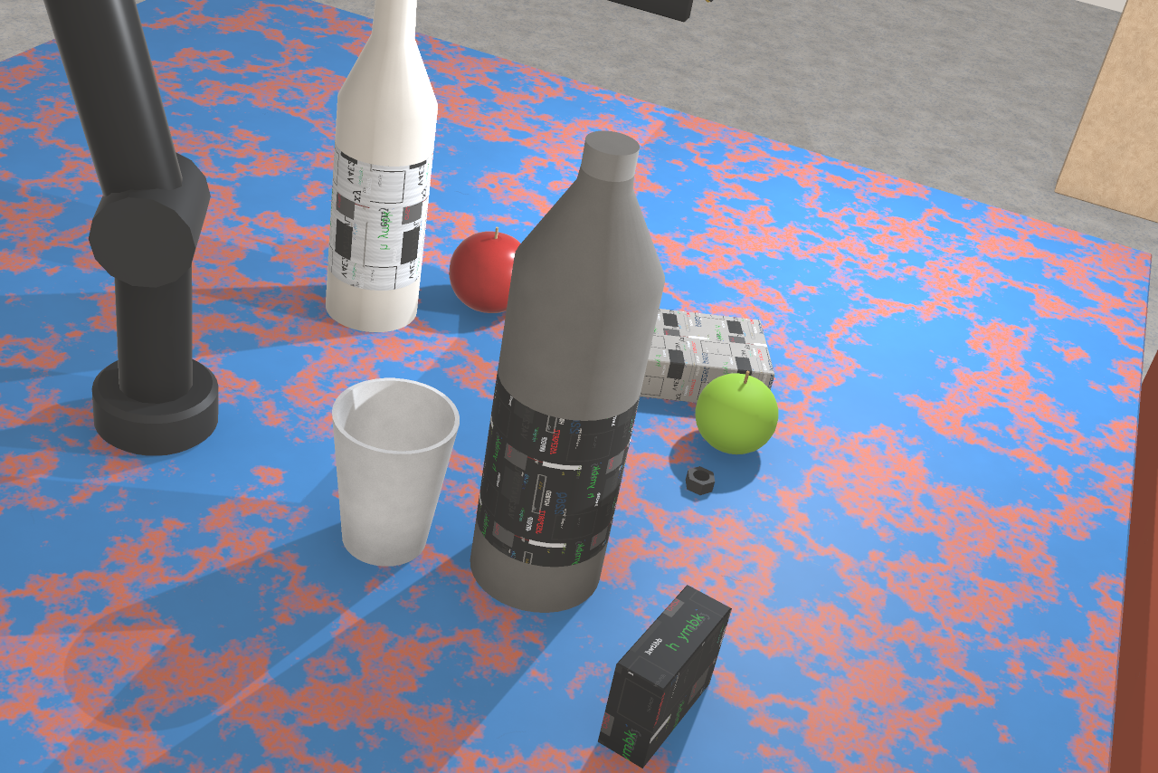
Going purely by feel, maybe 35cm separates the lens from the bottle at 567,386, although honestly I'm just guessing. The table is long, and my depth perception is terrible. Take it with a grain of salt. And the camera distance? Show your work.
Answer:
True size ≈ 8.5 cm
Opposite edges: (500, 360), (643, 382)
Apparent size = √((643 − 500)² + (382 − 360)²) = 145 px
Focal length ≈ 1380 px
Distance = focal length × true size / apparent size = 1380 × 8.5 / 145 = 80.9 cm
